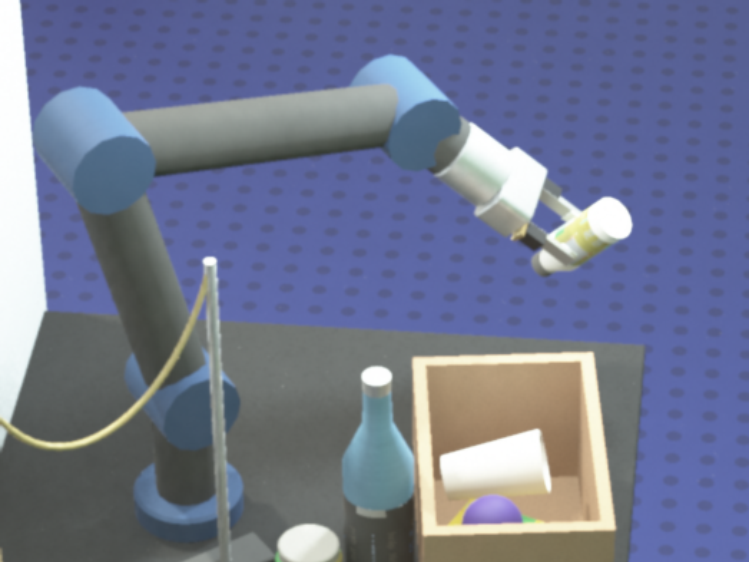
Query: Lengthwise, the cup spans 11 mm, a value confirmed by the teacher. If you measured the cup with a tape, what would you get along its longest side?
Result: Roughly 11 centimeters. The 11 mm figure must have the wrong number or unit.
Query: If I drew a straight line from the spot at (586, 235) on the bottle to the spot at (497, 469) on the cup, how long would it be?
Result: Around 33 centimeters.
